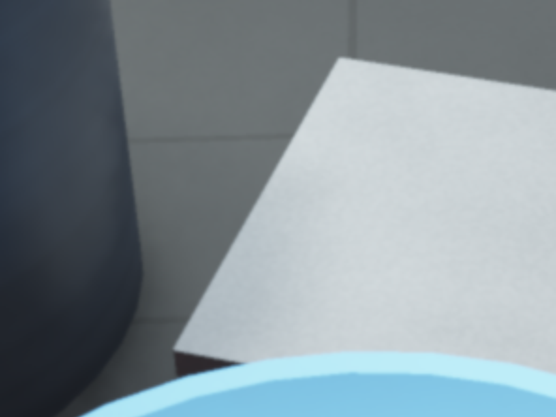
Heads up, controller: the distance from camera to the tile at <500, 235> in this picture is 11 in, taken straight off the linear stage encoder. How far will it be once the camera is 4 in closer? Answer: 7 in
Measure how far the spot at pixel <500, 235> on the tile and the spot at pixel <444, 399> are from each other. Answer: 1.7 in
